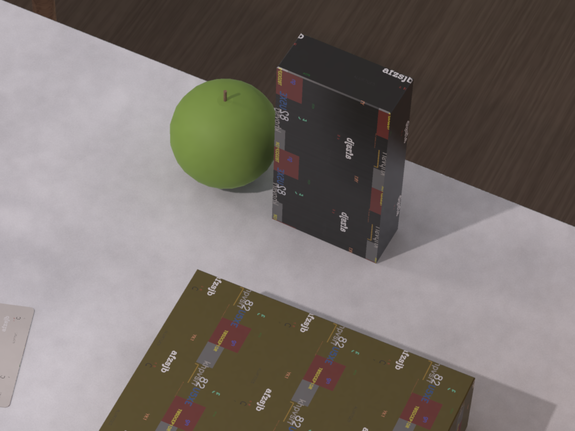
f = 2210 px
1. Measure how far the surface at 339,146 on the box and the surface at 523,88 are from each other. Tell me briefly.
~4.6 ft
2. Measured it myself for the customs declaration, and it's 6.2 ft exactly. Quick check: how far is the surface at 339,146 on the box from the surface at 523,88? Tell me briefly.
It comes to 6.2 ft.
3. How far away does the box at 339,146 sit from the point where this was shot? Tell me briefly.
It's 6.7 ft away.
